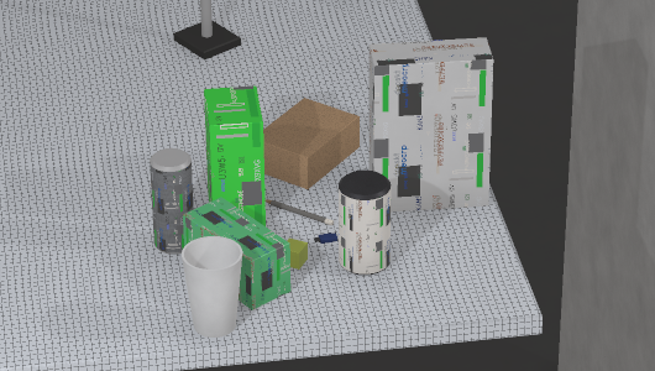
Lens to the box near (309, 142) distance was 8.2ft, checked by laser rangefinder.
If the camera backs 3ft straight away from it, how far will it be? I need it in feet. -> 11.2
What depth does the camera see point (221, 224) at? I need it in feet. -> 7.7
